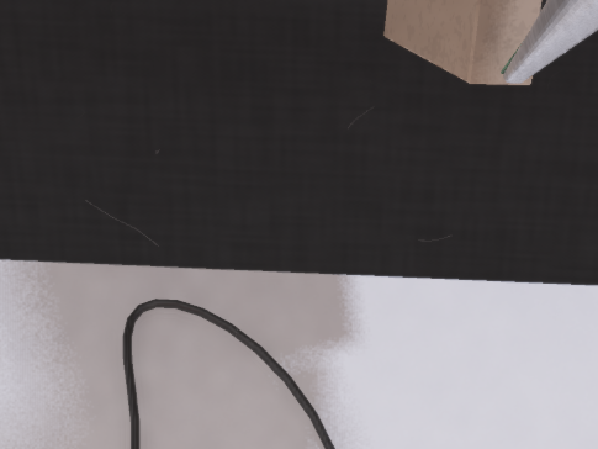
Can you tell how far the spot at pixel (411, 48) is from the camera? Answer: 0.896 meters.
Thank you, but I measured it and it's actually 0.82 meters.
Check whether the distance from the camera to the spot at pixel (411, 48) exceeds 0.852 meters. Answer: No.
